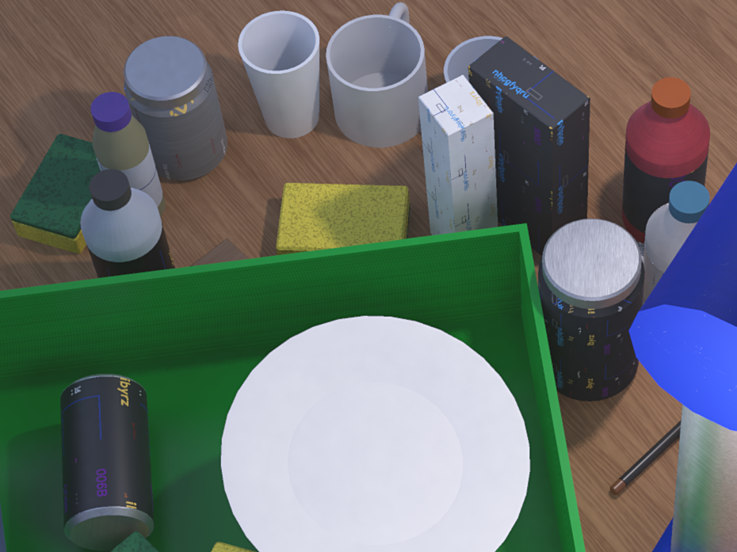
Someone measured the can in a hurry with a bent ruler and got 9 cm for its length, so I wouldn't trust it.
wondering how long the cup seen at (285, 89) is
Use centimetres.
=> about 11 cm
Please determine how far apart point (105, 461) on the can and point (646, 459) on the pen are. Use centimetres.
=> about 41 cm
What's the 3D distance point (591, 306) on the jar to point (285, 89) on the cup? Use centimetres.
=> about 36 cm
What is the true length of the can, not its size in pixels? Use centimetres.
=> about 13 cm
